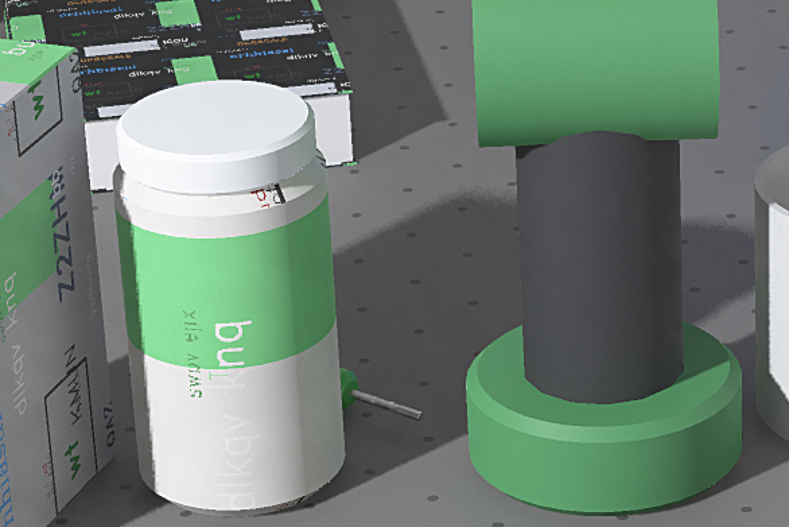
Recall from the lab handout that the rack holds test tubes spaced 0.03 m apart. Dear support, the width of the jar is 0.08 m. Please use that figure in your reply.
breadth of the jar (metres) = 0.08
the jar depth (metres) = 1.38
